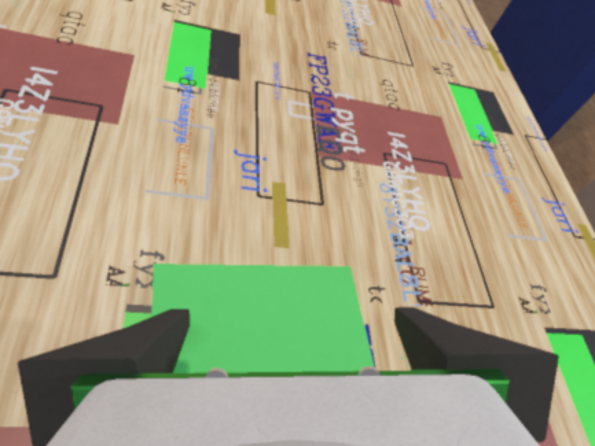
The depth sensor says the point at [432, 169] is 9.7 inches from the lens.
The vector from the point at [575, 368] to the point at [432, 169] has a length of 4.8 inches.
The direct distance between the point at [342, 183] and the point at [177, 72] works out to 4.2 inches.
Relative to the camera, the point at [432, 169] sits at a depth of 9.7 inches.
